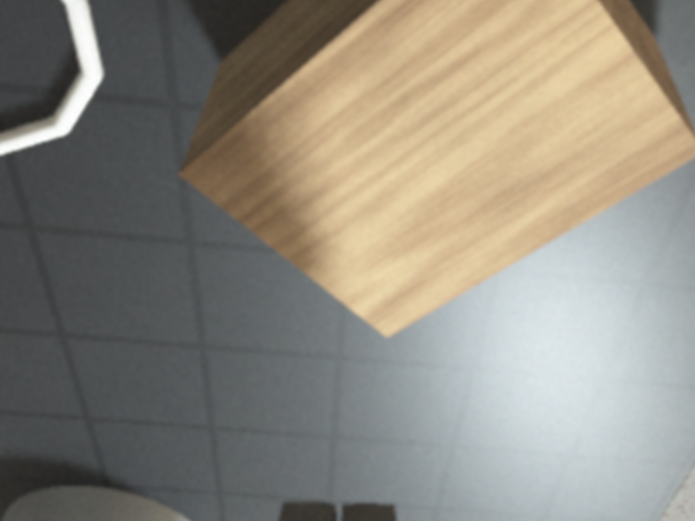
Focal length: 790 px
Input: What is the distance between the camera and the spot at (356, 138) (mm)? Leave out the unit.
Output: 112
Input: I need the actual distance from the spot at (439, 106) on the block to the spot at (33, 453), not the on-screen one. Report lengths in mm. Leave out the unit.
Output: 175
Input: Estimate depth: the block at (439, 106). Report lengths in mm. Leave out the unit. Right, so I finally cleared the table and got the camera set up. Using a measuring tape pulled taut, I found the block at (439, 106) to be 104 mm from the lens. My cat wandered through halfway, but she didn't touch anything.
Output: 104
